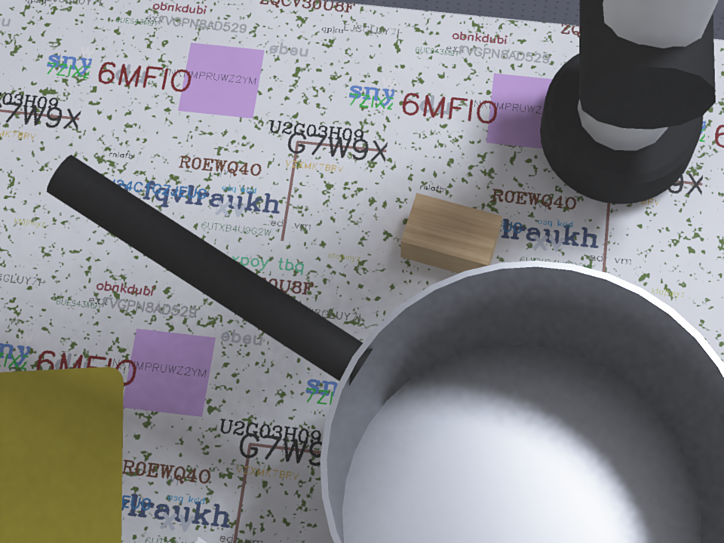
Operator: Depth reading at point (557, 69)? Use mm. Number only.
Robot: 895
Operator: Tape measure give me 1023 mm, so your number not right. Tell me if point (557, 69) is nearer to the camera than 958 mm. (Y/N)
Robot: N
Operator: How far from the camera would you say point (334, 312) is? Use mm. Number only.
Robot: 965
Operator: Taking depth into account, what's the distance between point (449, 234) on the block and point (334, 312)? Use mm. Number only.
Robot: 88
